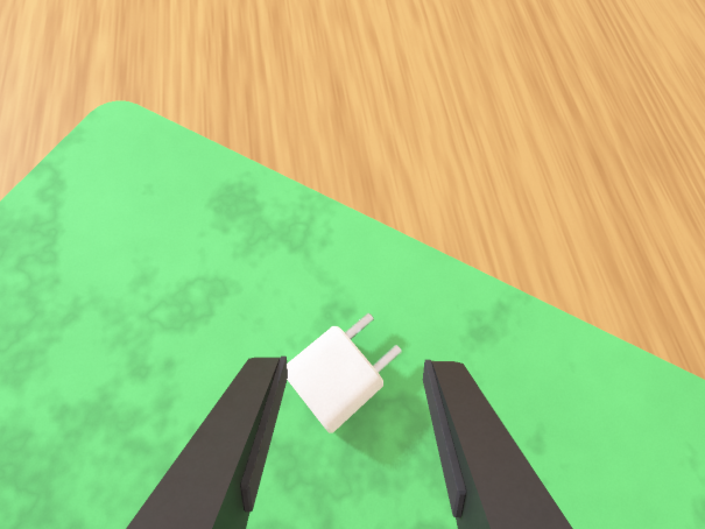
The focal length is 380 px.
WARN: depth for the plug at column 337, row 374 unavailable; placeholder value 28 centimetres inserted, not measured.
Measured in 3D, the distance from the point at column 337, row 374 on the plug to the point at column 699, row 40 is 36.2 centimetres.
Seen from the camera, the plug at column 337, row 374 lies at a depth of 15.5 centimetres.
